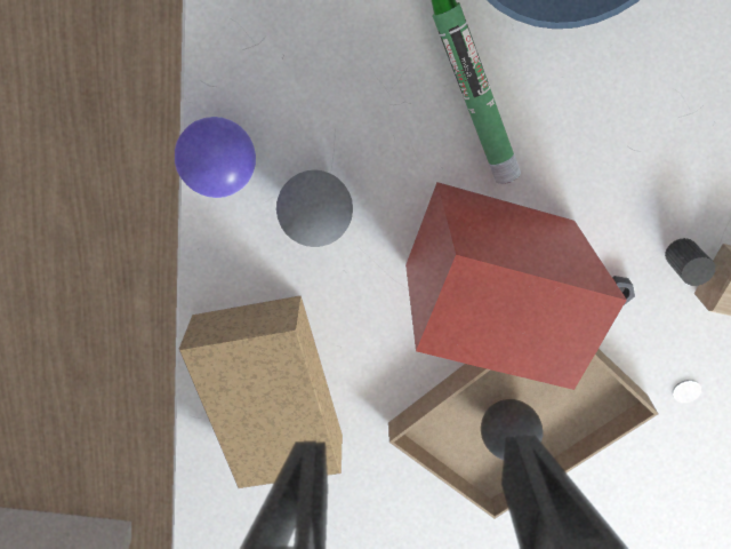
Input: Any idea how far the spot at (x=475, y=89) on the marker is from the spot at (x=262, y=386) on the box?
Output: approx 21.5 centimeters
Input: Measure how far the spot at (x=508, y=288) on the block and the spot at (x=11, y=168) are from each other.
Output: Around 112.9 centimeters.
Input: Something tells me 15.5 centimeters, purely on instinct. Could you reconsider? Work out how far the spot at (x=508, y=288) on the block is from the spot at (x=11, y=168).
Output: 112.9 centimeters or so.
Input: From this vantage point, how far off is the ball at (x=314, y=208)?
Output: That's 34.8 centimeters.
